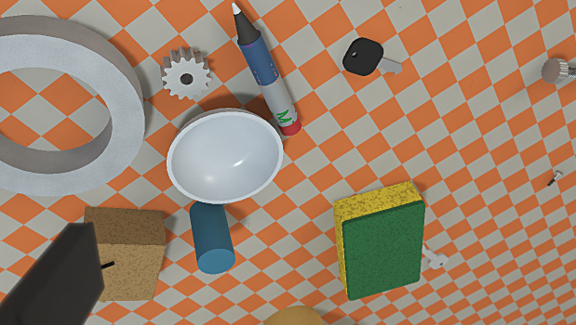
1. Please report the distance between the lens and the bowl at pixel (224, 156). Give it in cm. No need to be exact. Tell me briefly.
39 cm, roughly.
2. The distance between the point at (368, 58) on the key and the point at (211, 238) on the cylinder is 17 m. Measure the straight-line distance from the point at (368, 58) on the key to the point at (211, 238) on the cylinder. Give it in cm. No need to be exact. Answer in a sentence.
17 m can't be right. It looks like about 17 cm.
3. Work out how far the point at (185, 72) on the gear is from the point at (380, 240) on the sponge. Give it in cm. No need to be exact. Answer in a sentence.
I get 22 cm.
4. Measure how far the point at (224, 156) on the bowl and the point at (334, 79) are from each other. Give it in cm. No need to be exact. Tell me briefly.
Around 10 cm, point to point.
